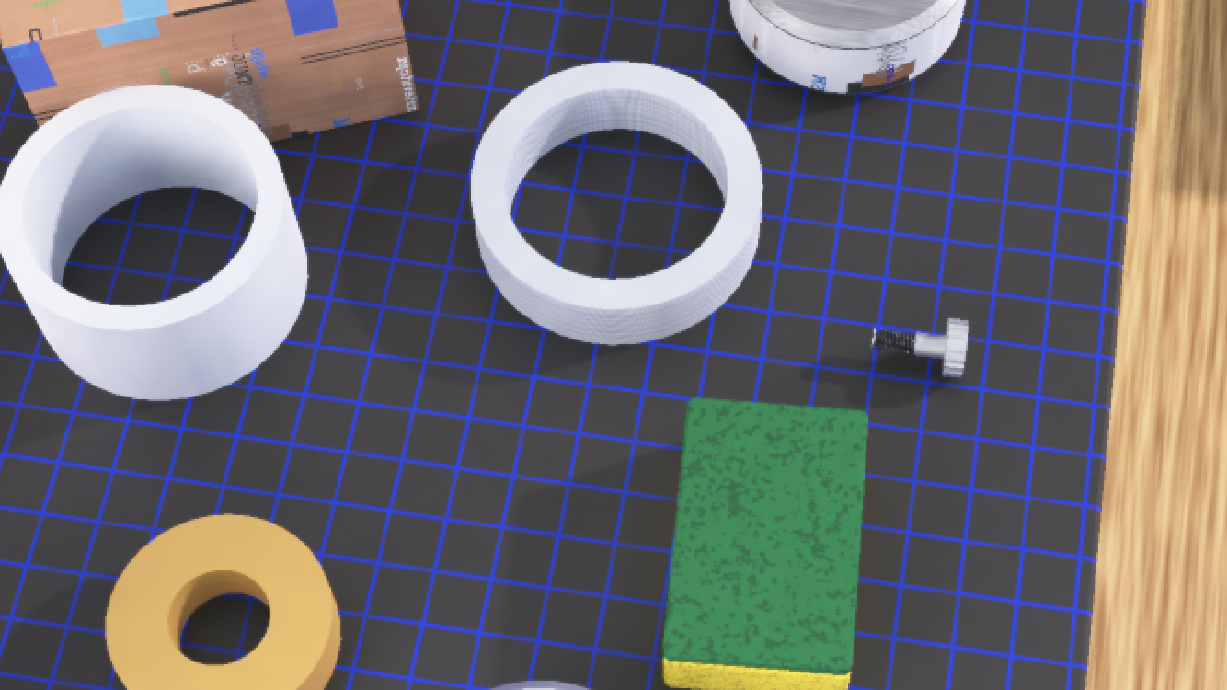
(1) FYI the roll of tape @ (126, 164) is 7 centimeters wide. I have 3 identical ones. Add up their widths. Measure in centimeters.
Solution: 21
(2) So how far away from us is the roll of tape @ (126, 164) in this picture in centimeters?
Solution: 58
